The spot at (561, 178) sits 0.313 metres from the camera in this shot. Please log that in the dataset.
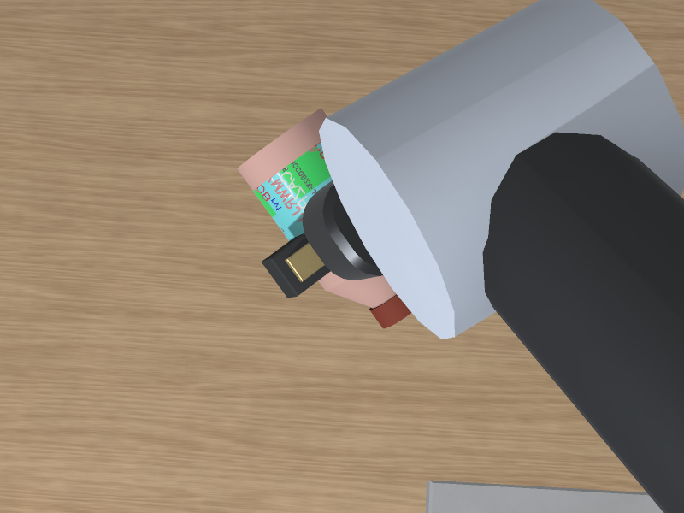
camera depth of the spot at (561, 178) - 0.313 metres
